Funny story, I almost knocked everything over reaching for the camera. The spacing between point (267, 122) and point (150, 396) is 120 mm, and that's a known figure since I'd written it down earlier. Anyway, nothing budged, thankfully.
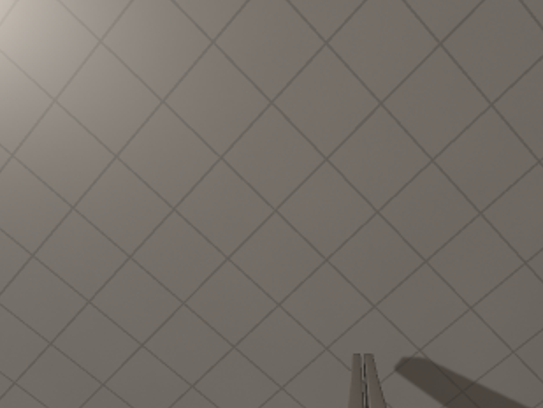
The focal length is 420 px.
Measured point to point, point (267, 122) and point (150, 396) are 120 mm apart.
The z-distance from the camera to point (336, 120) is 142 mm.
